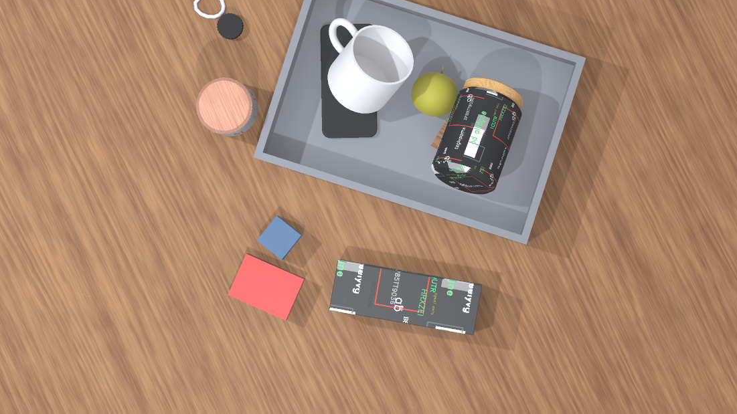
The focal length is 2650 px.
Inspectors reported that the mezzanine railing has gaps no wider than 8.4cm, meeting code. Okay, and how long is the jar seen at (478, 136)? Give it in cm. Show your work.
Depth: about 350.8 cm
Opposite edges: (458, 189), (498, 81)
Size in the image = sqrt((498 - 458)^2 + (189 - 81)^2) = 115 px
Physical size = depth * size in the image / focal length = 350.8 * 115 / 2650 = 15.2 cm
